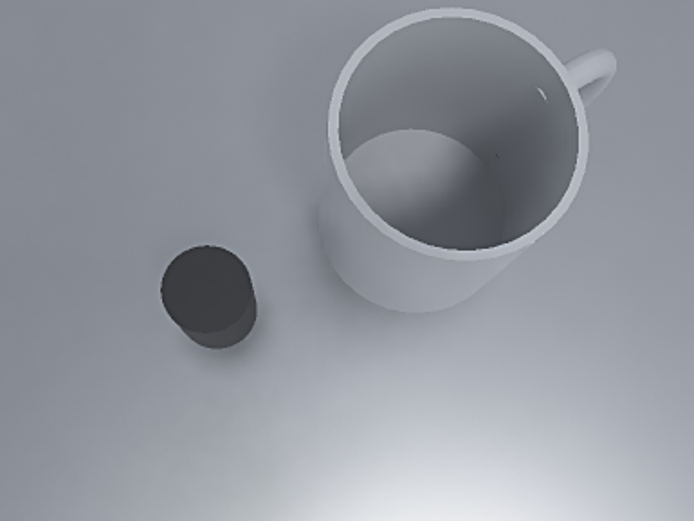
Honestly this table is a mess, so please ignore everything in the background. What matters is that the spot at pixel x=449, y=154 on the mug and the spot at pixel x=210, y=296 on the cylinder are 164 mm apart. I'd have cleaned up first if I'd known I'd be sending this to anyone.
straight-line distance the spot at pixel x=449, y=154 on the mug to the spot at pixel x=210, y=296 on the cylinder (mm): 164
